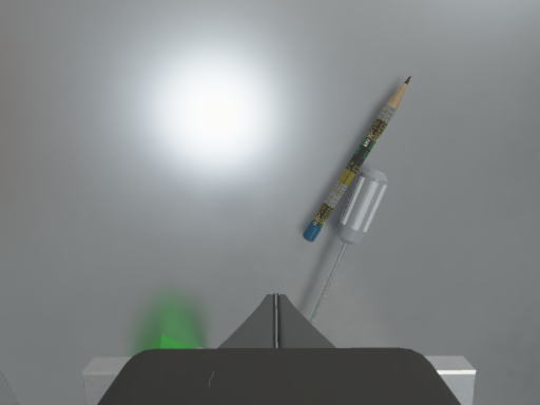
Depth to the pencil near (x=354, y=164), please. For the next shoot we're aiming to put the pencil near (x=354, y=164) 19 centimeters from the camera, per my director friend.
approx. 16.6 centimeters
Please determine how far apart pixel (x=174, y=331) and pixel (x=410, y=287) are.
approx. 15.2 centimeters
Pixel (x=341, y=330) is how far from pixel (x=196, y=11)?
approx. 19.8 centimeters
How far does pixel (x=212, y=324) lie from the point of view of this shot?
approx. 18.8 centimeters
